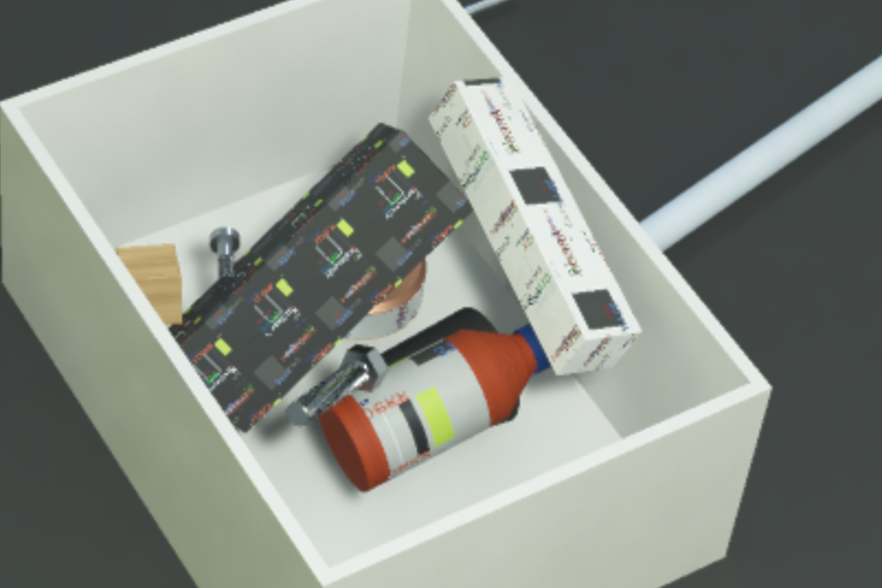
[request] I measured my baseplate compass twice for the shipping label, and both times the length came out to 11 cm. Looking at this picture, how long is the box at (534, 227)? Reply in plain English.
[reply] 20 cm, roughly.
